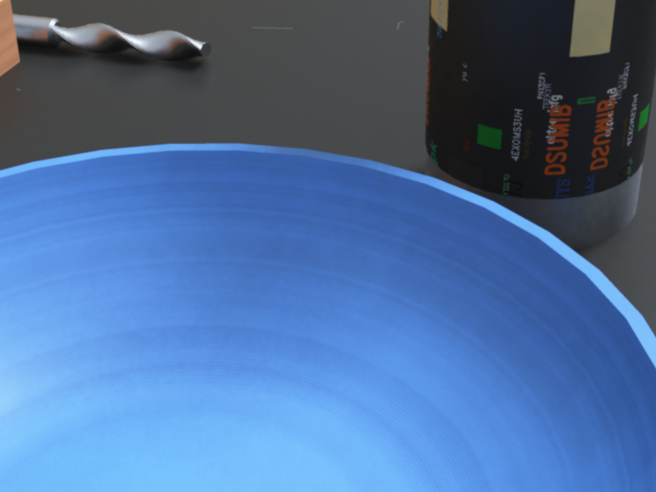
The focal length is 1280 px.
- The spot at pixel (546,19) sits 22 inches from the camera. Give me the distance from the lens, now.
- 22 inches.
